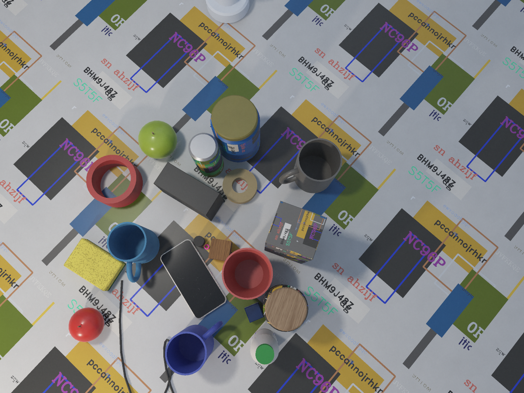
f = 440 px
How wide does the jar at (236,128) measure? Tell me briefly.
Measured across, the jar at (236,128) comes to 3.4in.

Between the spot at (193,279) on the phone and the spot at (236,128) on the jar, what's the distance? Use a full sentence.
The vector from the spot at (193,279) on the phone to the spot at (236,128) on the jar has a length of 12.2in.

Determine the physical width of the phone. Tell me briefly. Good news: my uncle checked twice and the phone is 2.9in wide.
The width across the phone works out to 2.9in.

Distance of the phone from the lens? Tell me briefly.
The camera sees the phone at a depth of 35.4in.

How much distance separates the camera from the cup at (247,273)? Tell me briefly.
The cup at (247,273) is at a depth of 35.7in.

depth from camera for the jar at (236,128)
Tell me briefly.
The jar at (236,128) is at a depth of 31.6in.

